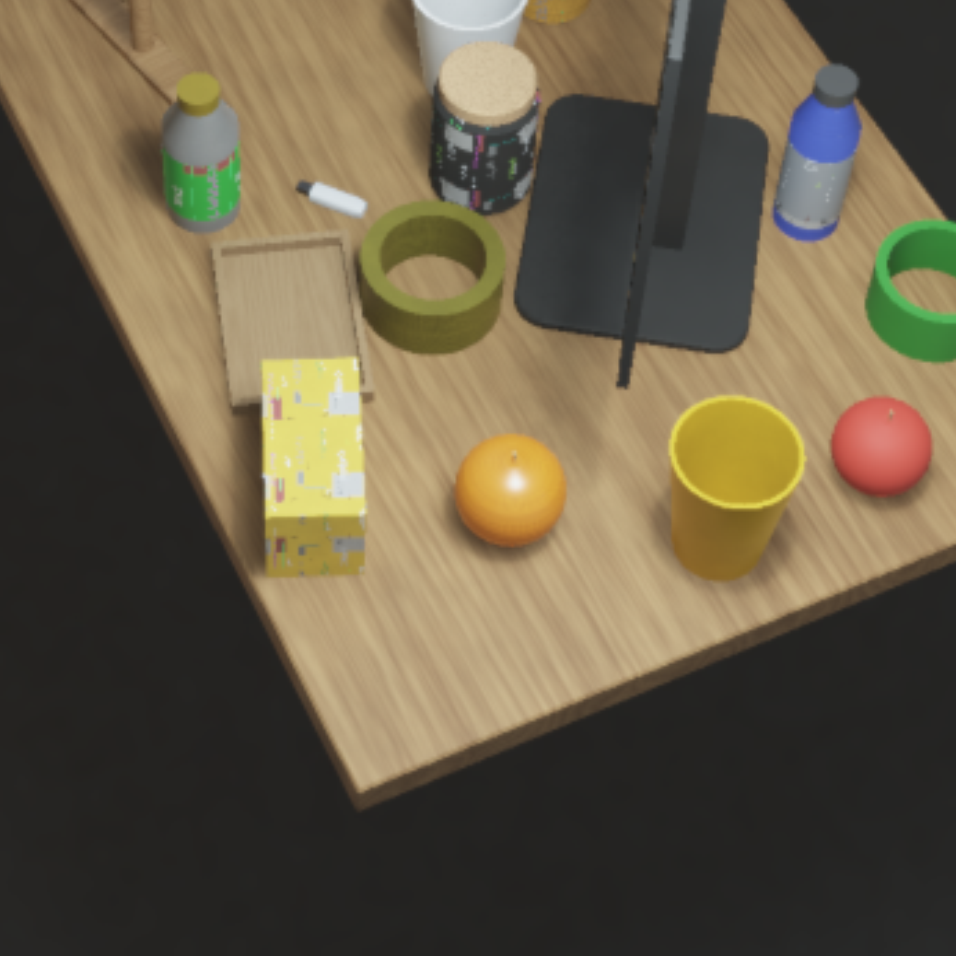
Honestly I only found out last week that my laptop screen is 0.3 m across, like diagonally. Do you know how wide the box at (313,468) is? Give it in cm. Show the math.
Depth ~ 180.6 cm
Endpoints: (266, 468), (363, 468)
Apparent size = 363 - 266 = 97 px
Focal length ~ 2760 px
Physical size = depth * apparent size / focal length = 180.6 * 97 / 2760 = 6.3 cm
